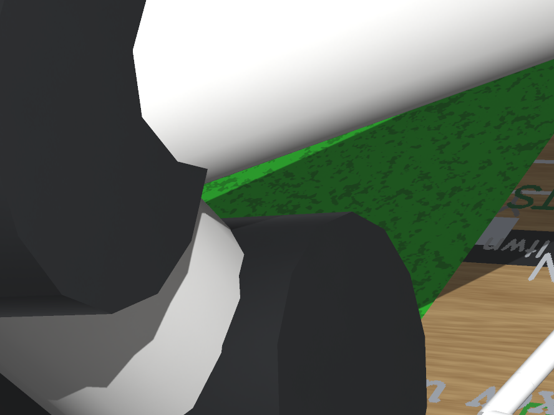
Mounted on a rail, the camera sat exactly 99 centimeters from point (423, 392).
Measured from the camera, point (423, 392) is 99 centimeters away.
